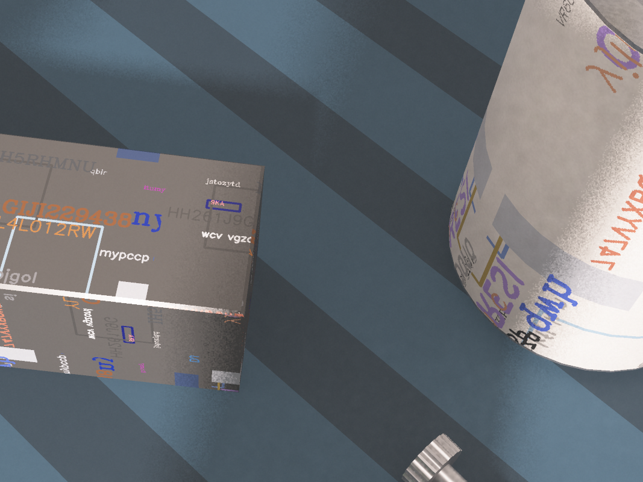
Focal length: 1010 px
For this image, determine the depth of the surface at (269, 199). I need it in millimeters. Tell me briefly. It's roughly 279 millimeters from the lens.
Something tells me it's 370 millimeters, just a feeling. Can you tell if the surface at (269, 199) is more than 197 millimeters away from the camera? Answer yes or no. yes
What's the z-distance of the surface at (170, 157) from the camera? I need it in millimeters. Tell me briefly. It's 234 millimeters away.
